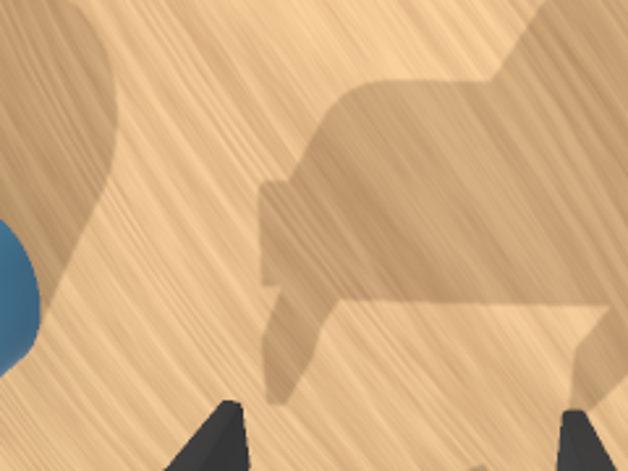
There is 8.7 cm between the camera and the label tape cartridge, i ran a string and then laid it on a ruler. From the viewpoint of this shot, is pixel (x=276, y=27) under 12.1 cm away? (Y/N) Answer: N
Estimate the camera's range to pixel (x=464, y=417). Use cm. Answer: about 15.1 cm
